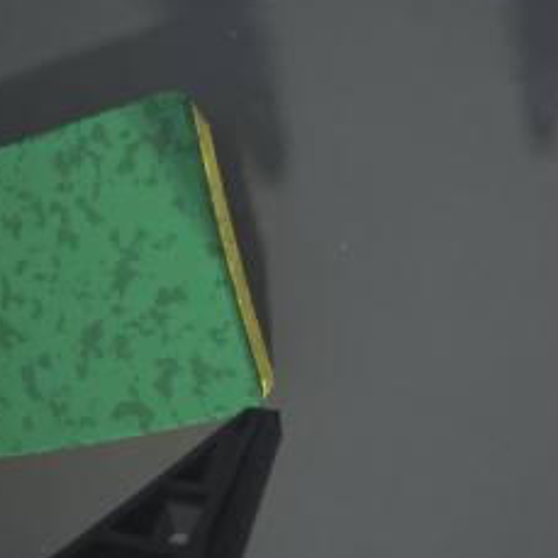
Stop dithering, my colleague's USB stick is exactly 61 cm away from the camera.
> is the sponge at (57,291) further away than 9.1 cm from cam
yep
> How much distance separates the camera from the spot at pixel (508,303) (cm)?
12.7
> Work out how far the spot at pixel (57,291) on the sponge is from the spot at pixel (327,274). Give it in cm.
6.2
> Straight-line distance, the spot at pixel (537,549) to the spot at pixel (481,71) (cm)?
12.9
